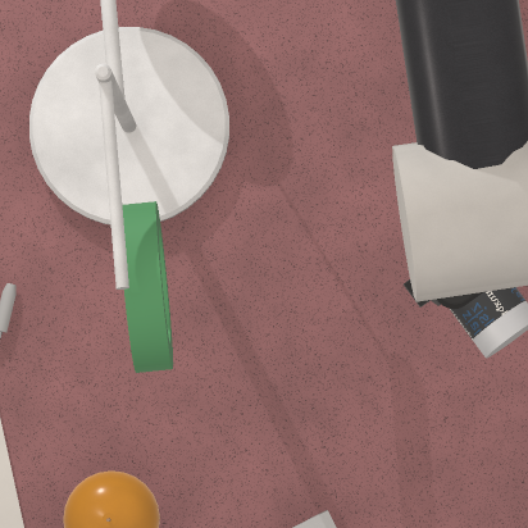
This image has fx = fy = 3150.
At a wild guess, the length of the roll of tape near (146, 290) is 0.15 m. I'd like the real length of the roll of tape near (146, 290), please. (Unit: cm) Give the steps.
Depth ≈ 203.1 cm
Opposite edges: (137, 204), (154, 371)
Size in pixels = √((154 − 137)² + (371 − 204)²) = 168 px
Real size = depth × size in pixels / focal length = 203.1 × 168 / 3150 = 10.8 cm
